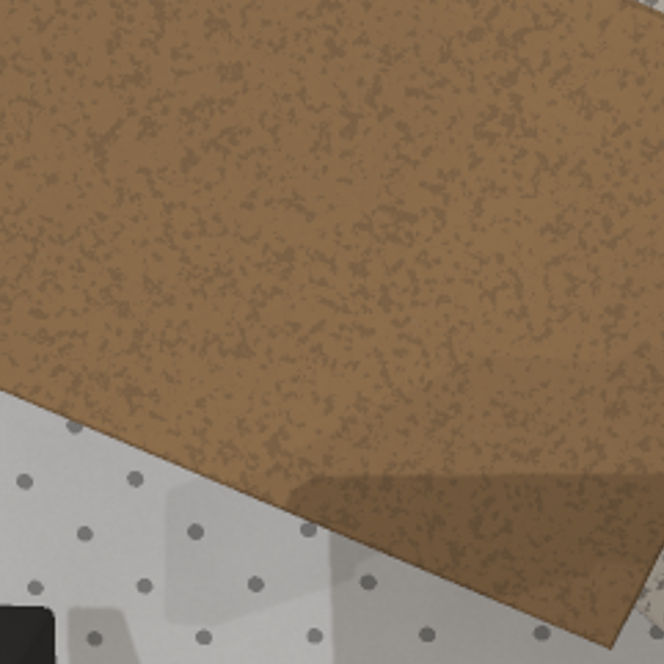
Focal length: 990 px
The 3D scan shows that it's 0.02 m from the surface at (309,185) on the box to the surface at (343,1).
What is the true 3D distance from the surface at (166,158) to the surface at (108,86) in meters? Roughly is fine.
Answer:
The vector from the surface at (166,158) to the surface at (108,86) has a length of 0.01 m.
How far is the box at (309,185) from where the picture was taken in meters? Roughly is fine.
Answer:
The box at (309,185) sits 0.11 m from the camera.
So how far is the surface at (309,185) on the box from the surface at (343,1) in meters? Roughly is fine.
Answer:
Going straight from the surface at (309,185) on the box to the surface at (343,1) covers 0.02 m.
